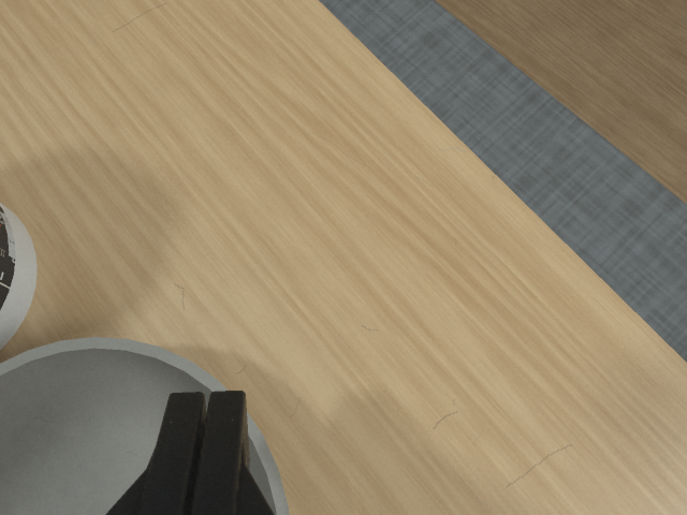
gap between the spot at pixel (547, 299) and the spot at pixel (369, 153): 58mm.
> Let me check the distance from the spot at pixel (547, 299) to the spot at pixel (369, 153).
58mm
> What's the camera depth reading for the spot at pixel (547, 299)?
163mm
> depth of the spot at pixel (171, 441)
88mm
